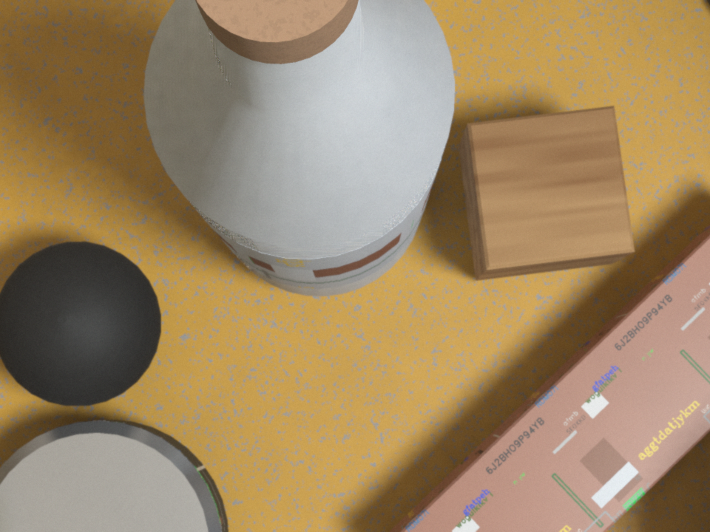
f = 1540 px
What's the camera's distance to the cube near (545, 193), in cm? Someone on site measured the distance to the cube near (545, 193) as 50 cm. 50
